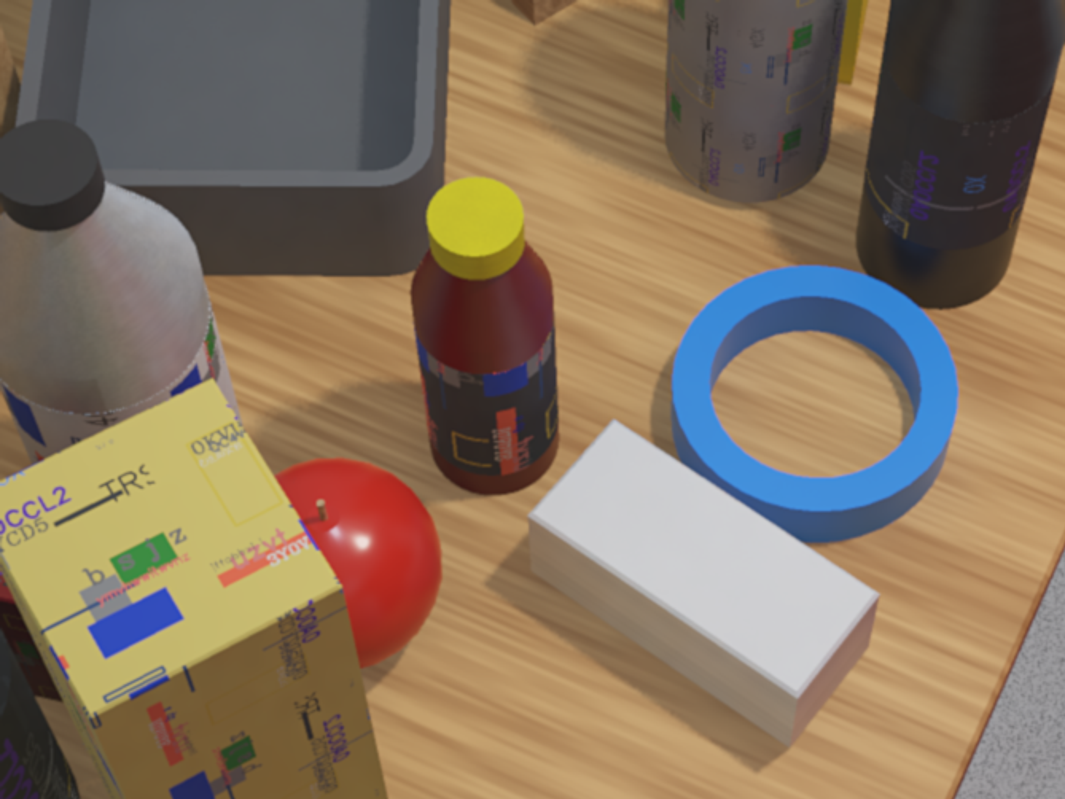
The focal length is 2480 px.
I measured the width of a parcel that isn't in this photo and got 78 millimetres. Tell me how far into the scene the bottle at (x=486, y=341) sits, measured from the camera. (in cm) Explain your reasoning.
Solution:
Real size: about 4.5 cm
Endpoints: (416, 340), (554, 332)
Size in pixels = sqrt((554 - 416)^2 + (340 - 332)^2) = 138 px
Distance = focal length * real size / size in pixels = 2480 * 4.5 / 138 = 80.9 cm
